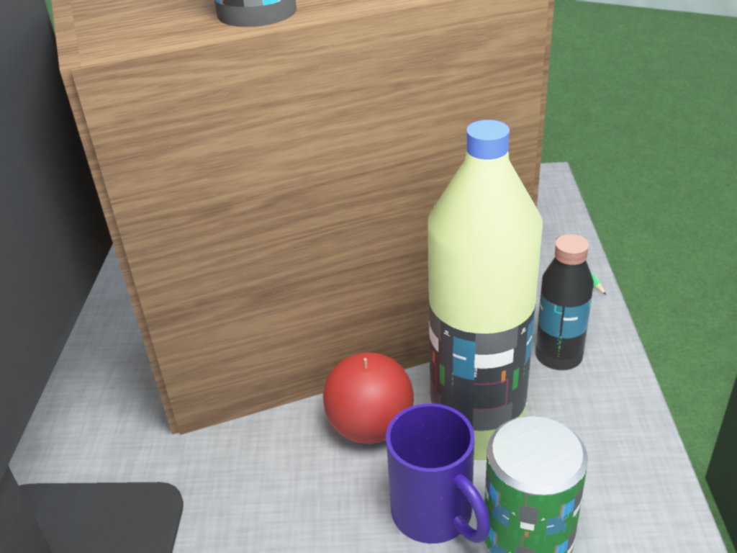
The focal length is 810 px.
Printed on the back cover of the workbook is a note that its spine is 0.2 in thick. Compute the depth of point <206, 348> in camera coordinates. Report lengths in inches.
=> About 28.8 in from the camera.
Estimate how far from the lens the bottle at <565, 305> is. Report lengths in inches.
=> Estimated at 30.3 in.
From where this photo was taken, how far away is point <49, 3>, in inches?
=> 159.5 in or so.
